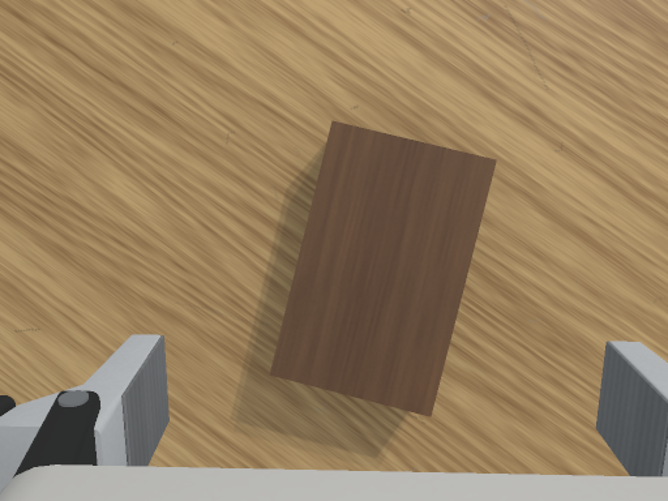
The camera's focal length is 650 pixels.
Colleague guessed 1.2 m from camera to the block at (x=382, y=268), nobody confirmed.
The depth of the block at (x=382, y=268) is 0.17 m.
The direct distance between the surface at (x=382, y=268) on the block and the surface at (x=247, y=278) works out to 0.046 m.
